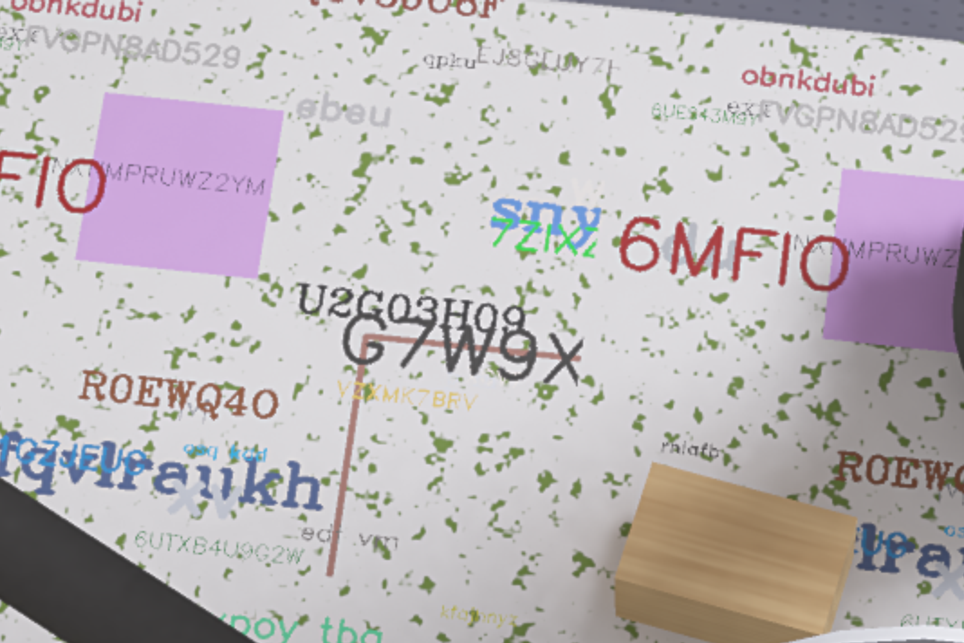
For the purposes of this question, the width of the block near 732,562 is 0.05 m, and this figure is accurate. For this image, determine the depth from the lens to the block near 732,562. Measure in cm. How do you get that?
True size = 5.0 cm (given)
Edges: (629, 537), (840, 595)
Size in pixels = √((840 − 629)² + (595 − 537)²) = 219 px
Focal length ≈ 4770 px
Depth = focal length × true size ÷ size in pixels = 4770 × 5.0 ÷ 219 = 108.9 cm
